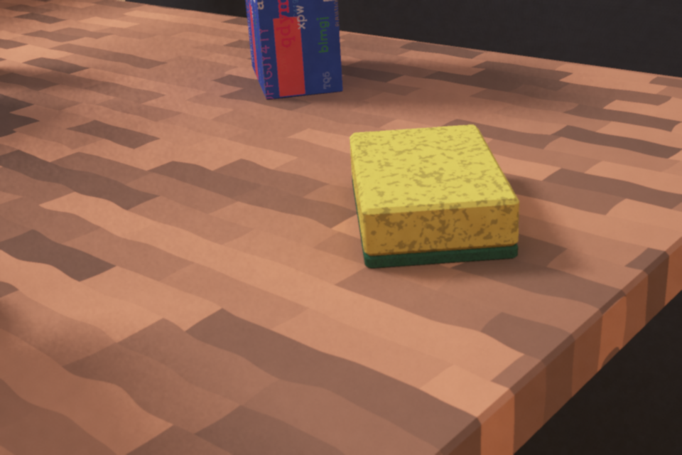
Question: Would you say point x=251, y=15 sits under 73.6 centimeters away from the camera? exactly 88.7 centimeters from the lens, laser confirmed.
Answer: No.

